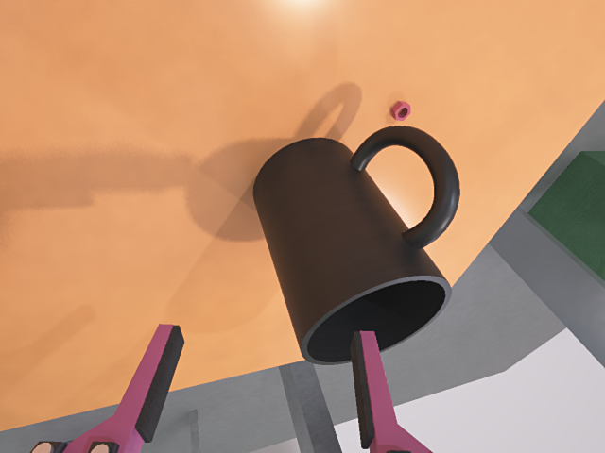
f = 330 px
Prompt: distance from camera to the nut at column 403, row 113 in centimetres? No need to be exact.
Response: about 20 cm

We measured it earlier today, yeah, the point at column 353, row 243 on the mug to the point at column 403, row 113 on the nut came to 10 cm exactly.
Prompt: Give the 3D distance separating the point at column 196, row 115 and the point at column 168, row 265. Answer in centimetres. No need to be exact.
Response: about 11 cm

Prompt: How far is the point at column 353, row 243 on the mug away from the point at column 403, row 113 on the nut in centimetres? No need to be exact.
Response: 10 cm

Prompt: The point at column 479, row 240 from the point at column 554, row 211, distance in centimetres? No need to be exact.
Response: about 168 cm

